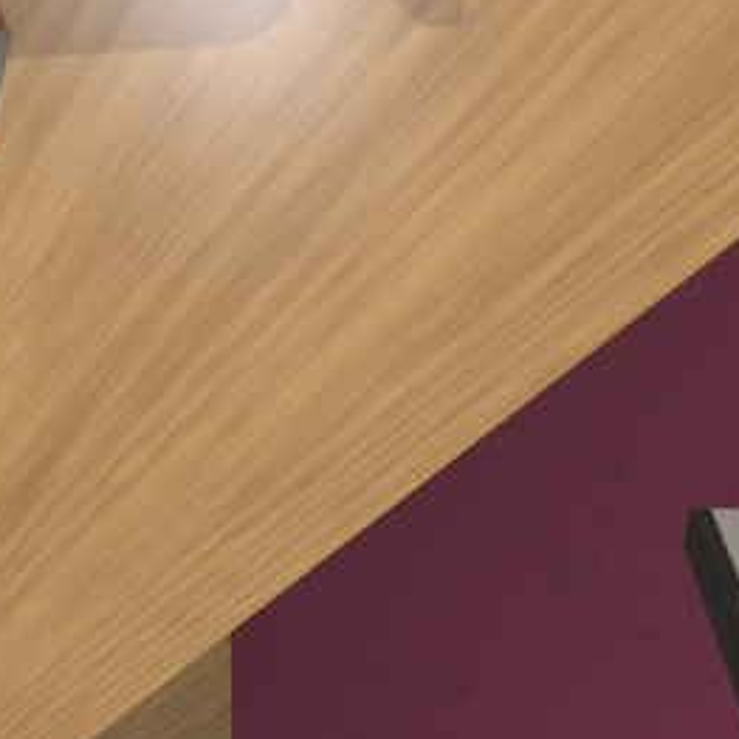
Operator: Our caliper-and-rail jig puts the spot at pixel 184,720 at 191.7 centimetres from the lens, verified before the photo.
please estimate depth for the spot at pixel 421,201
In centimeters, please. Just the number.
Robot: 20.4
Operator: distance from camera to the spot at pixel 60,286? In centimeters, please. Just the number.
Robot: 21.2
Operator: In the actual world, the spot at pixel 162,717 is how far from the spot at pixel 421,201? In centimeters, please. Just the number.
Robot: 186.5
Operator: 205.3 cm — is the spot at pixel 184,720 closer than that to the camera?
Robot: yes
